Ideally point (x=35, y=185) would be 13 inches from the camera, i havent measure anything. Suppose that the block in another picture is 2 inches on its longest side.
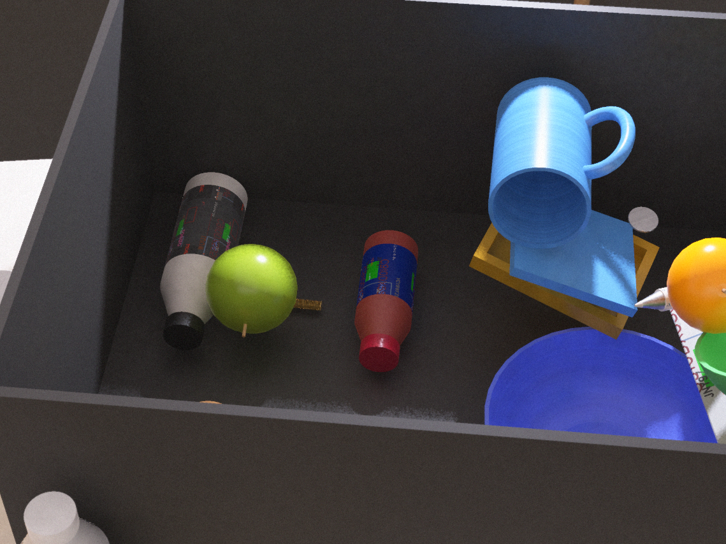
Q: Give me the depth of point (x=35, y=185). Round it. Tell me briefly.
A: About 49 inches.
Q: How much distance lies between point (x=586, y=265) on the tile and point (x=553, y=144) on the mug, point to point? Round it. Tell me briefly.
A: Estimated: 4 inches.
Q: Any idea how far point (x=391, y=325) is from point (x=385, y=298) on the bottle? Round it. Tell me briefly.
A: ~1 inch
